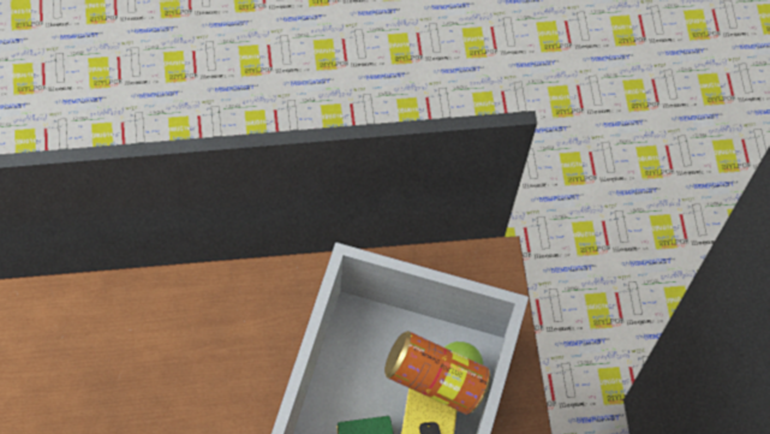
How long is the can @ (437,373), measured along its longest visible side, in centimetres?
13 centimeters
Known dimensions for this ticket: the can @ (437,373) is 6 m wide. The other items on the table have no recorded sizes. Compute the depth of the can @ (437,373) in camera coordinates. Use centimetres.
194 centimeters
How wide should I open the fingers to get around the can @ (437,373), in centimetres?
Roughly 6 centimeters. The 6 m figure must have the wrong number or unit.
